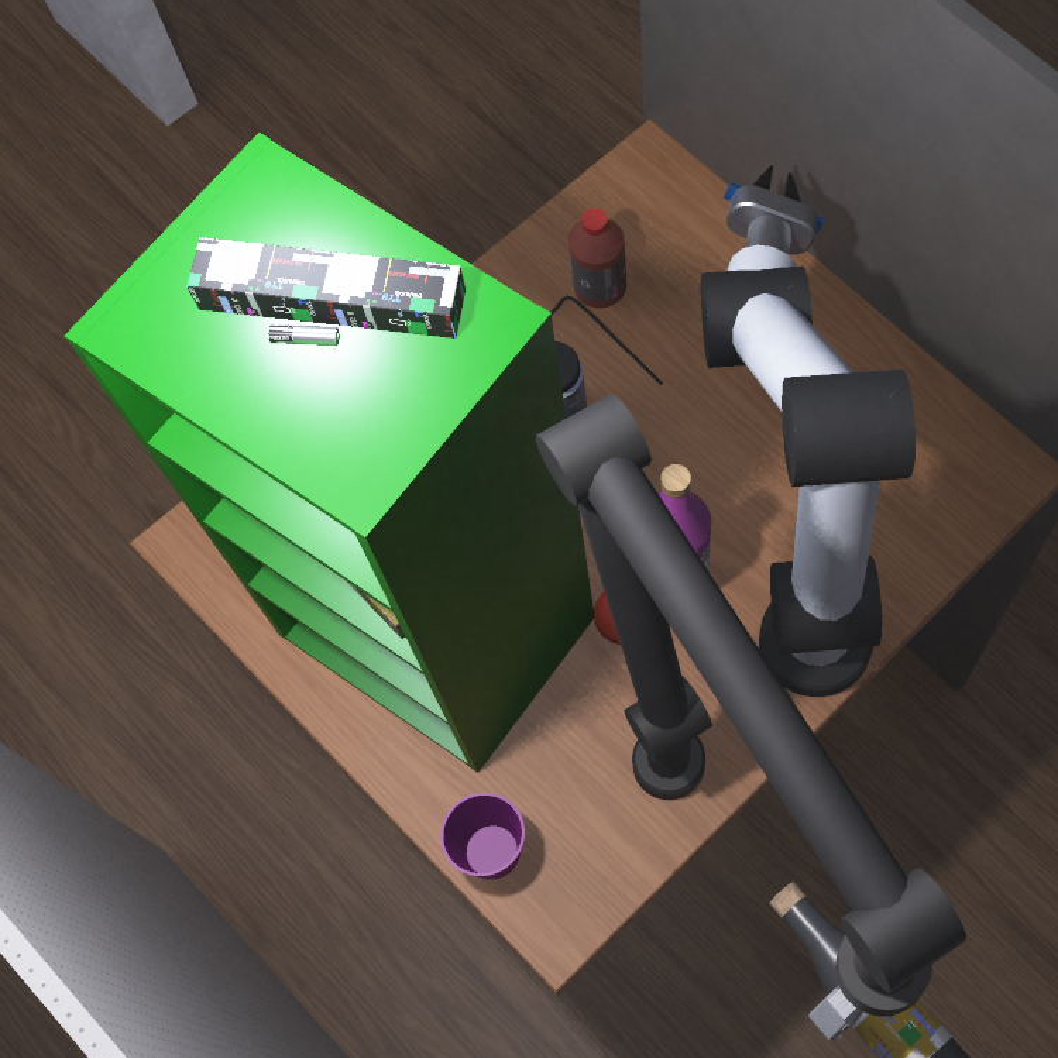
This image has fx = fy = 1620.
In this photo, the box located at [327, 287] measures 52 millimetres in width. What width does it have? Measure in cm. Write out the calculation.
Physical size = 5.2 cm (given)
So the width is 5.2 cm.
